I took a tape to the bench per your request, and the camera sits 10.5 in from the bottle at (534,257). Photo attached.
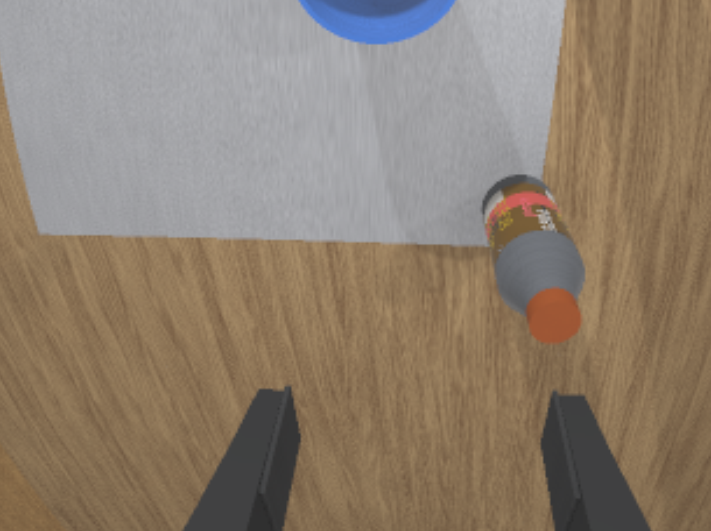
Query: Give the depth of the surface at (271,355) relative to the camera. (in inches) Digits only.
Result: 17
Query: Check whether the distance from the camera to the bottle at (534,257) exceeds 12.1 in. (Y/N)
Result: N
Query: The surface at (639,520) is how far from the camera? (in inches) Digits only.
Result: 2.5
